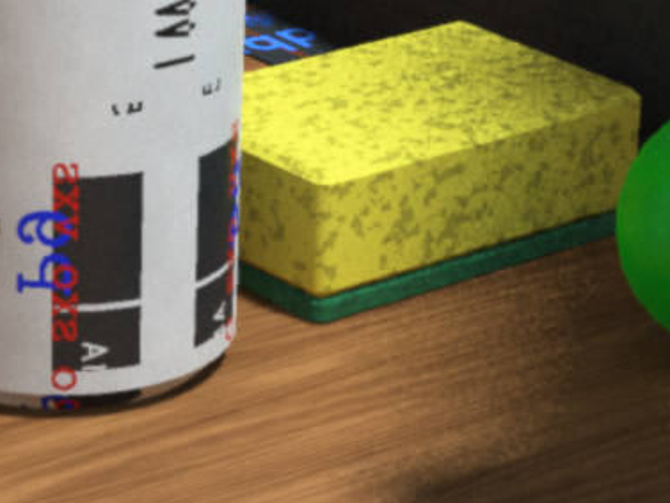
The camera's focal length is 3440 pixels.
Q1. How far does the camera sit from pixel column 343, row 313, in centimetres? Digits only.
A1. 76.7

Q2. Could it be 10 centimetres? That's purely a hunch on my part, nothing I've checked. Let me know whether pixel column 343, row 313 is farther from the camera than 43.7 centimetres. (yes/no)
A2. Yes.

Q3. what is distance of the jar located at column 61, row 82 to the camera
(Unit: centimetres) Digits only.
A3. 68.5

